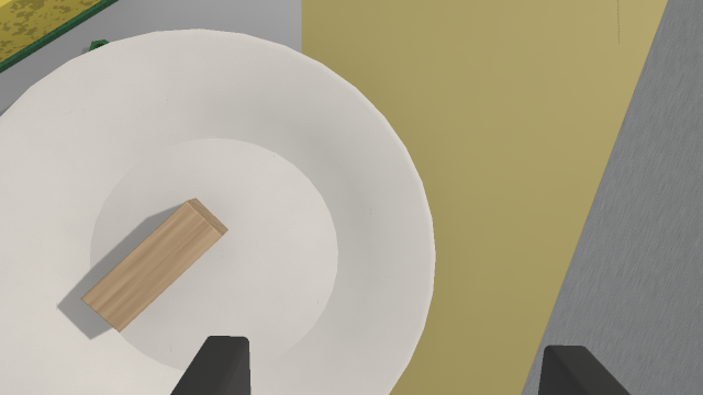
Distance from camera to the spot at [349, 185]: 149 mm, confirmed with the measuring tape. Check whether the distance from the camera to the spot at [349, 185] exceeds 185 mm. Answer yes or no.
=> no
